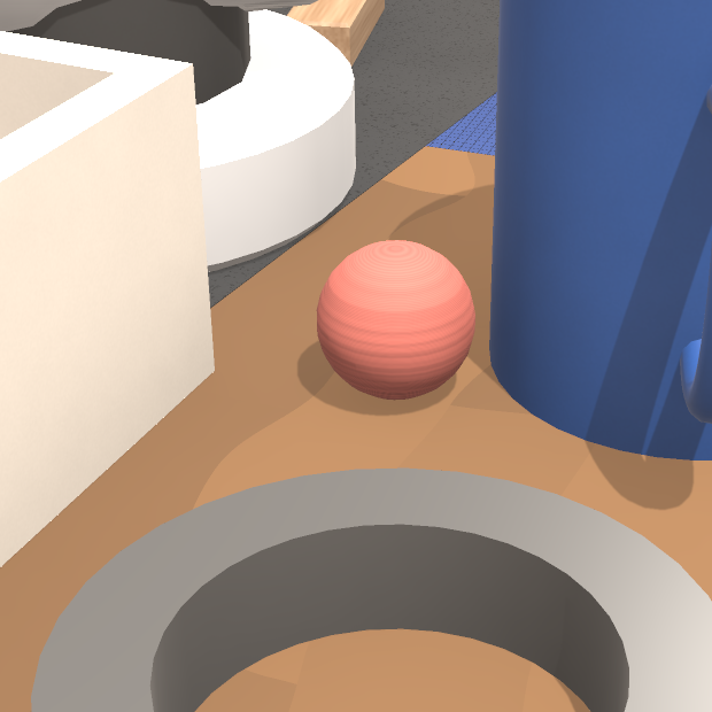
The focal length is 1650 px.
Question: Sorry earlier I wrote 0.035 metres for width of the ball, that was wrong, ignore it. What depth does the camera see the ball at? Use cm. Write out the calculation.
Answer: True size: about 3.5 cm
Edge pixels: (317, 319), (474, 319)
Apparent size = 474 - 317 = 157 px
Distance from the camera = focal length * true size / apparent size = 1650 * 3.5 / 157 = 36.8 cm
